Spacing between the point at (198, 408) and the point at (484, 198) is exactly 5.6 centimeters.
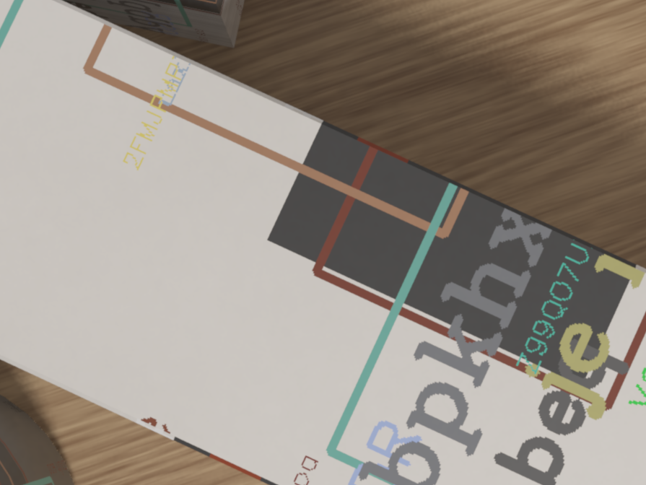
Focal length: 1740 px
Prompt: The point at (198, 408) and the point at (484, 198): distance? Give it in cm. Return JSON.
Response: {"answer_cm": 5.6}

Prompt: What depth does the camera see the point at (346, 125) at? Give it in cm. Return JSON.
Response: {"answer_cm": 33.6}

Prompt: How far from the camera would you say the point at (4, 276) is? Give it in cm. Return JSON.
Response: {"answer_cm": 27.6}

